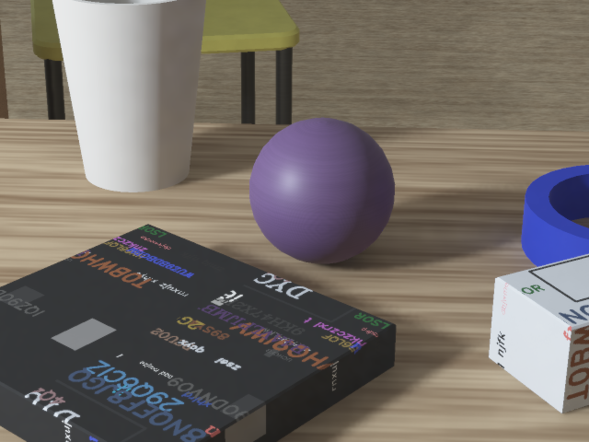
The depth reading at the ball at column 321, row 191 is 22.3 inches.
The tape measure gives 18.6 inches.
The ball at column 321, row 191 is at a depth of 18.6 inches.
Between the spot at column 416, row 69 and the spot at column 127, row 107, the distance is 93.9 inches.
